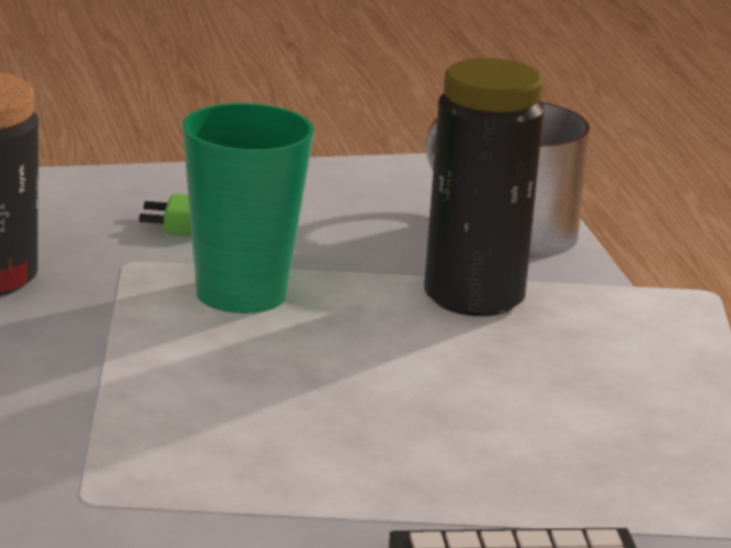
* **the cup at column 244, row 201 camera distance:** 1.6 metres
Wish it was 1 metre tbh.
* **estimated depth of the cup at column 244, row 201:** 1.6 metres
